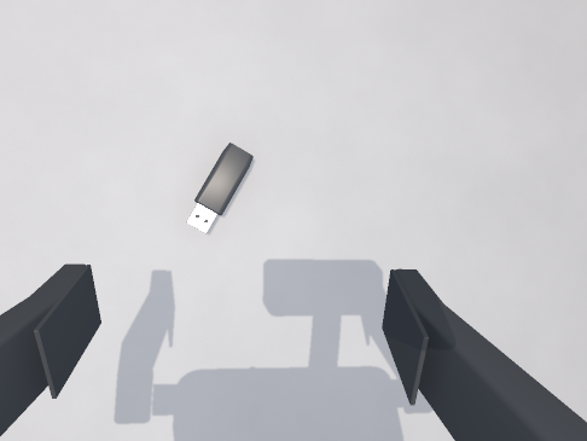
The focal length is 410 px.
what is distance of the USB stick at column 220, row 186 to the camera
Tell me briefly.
Around 0.21 m.
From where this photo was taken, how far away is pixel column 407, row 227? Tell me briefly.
0.246 m or so.
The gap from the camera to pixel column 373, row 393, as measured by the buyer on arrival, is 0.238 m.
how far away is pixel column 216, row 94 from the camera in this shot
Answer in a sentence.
That's 0.22 m.
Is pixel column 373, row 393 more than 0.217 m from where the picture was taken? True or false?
true
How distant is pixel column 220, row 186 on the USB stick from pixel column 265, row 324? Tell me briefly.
0.079 m
